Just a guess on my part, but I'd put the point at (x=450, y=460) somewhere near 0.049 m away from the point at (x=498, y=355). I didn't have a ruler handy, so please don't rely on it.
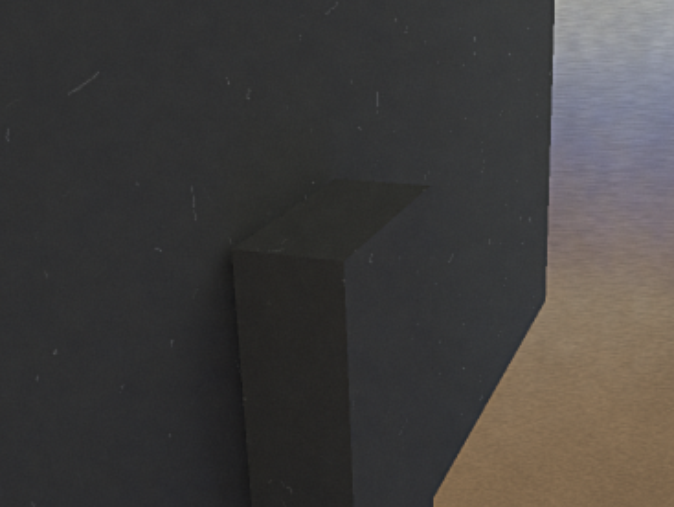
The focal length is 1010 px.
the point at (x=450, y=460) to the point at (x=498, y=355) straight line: 0.074 m.
